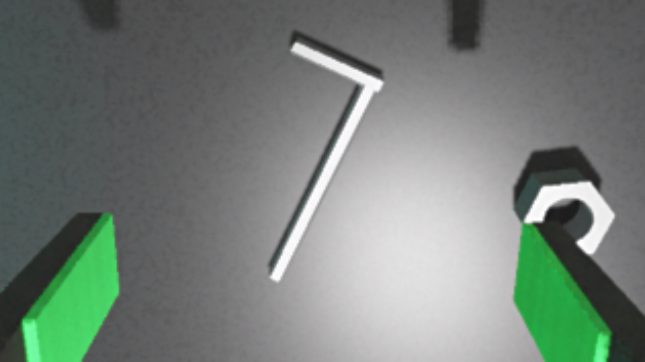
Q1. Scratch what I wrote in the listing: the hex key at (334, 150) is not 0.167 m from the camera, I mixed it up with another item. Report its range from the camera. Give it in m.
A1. 0.214 m.

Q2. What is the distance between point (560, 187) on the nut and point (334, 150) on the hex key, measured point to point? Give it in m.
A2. 0.075 m.

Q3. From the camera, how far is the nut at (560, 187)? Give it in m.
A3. 0.206 m.

